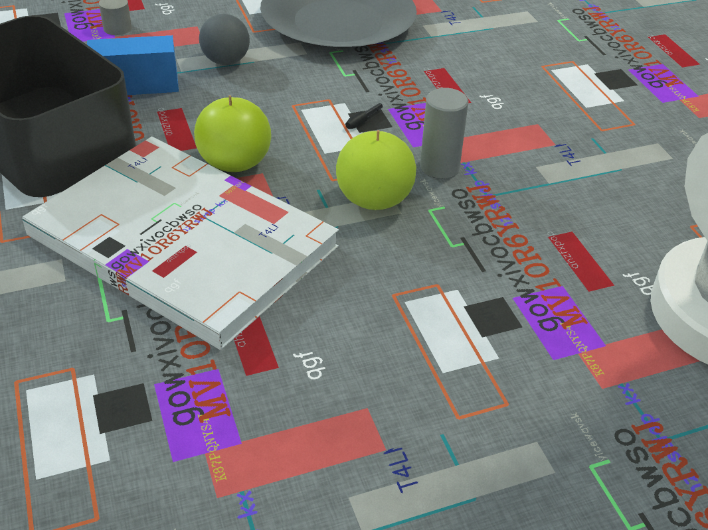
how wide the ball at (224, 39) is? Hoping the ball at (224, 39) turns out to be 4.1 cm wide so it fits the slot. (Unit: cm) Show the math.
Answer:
Distance from the camera ≈ 101.1 cm
Edge pixels: (206, 21), (242, 57)
Span in pixels = sqrt((242 - 206)^2 + (57 - 21)^2) = 51 px
Focal length ≈ 900 px
Real span = distance from the camera * span in pixels / focal length = 101.1 * 51 / 900 = 5.7 cm
